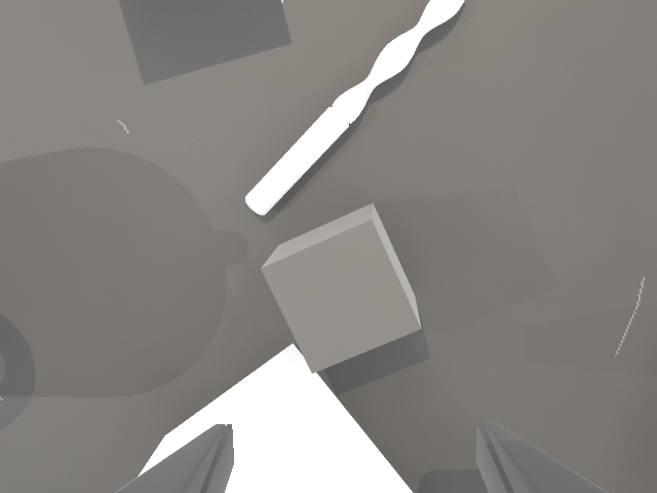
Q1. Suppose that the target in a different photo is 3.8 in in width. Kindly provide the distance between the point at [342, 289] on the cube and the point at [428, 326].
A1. 1.8 in

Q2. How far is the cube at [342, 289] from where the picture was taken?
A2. About 6.8 in.

